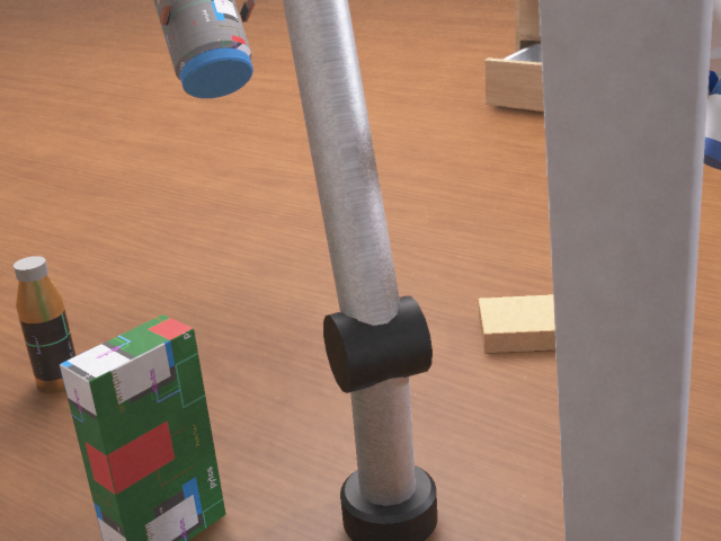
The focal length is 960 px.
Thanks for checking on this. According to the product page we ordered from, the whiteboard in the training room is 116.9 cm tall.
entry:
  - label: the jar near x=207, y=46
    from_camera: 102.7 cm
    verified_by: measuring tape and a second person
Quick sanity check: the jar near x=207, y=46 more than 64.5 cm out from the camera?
Yes
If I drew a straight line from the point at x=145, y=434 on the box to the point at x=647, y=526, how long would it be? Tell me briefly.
I get 42.3 cm.
